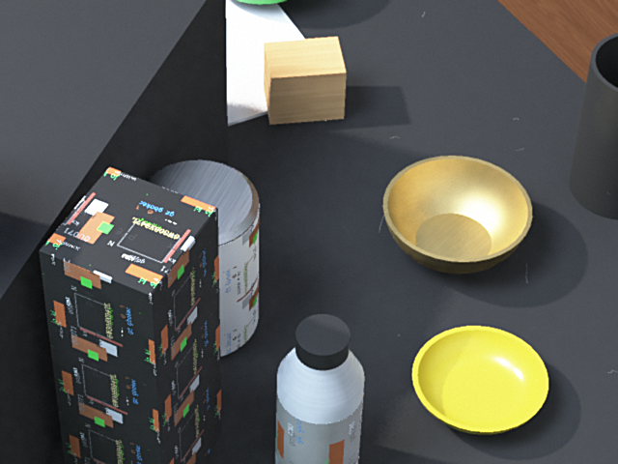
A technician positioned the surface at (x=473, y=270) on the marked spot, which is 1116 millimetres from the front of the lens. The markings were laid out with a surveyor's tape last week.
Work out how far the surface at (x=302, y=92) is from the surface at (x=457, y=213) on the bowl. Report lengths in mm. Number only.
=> 137
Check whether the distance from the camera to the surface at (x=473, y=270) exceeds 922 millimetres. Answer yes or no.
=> Yes.
